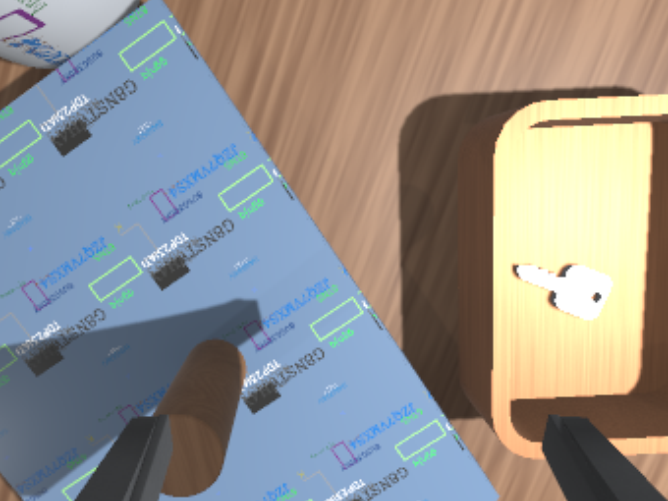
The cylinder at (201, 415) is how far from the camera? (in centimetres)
15.1 cm.
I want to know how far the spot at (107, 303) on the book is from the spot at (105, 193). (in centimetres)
4 cm.
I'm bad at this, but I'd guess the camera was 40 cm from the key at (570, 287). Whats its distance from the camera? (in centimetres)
24.1 cm.
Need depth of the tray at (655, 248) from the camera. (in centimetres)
24.5 cm.
